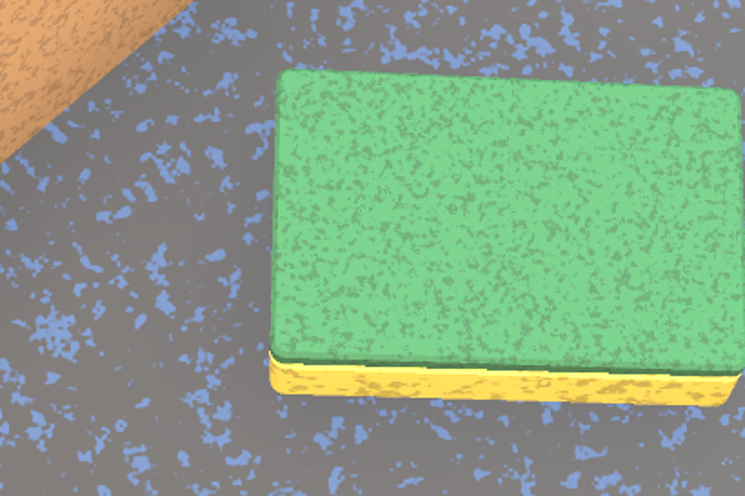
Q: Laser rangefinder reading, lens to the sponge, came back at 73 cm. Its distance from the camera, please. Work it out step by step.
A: Depth = 73.0 cm, as given
So the depth is 73.0 cm.
